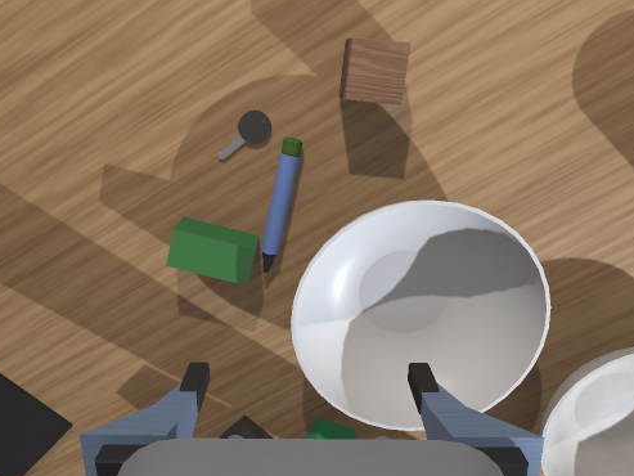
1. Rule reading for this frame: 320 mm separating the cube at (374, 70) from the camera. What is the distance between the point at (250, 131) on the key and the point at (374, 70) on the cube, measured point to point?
approximately 107 mm
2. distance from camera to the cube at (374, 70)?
320 mm
